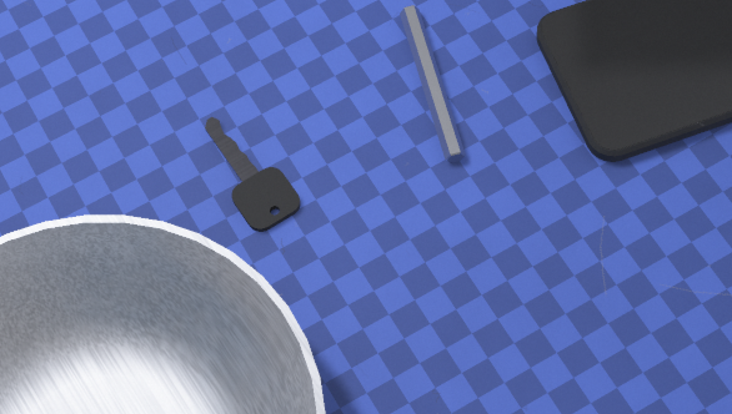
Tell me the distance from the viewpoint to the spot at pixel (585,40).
61.4 cm
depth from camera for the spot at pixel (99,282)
56.8 cm
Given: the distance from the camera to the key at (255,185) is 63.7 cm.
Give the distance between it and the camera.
63.7 cm
